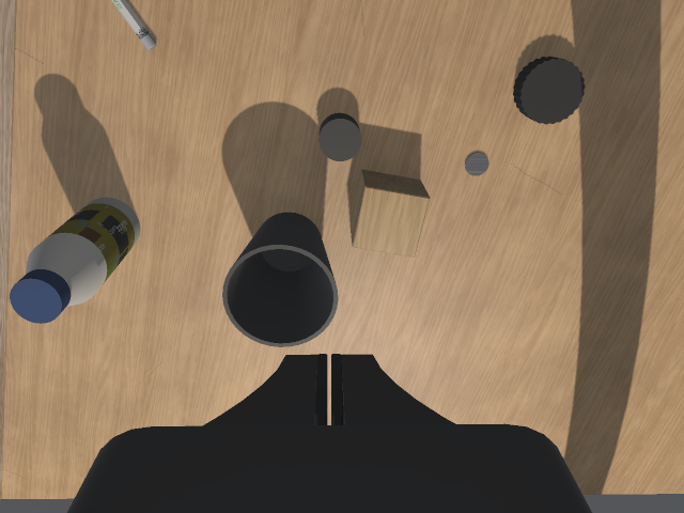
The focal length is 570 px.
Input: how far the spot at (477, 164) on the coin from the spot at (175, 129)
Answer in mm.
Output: 227
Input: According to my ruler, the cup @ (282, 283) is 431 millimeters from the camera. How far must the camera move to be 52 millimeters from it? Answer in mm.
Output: 379
